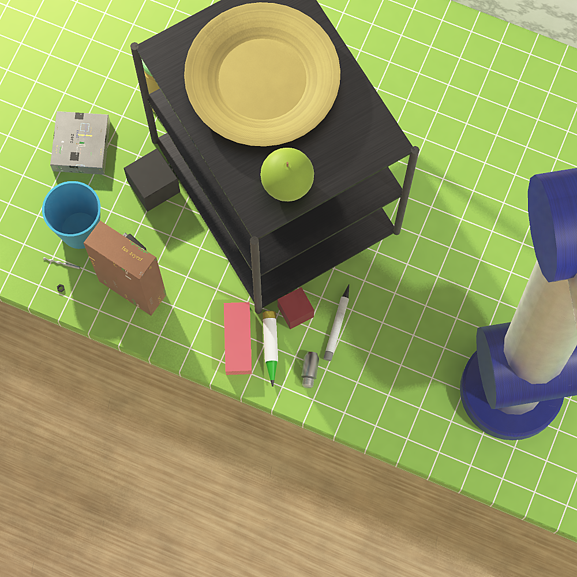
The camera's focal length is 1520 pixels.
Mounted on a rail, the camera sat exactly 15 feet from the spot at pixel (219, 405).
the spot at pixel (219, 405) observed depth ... 15 feet
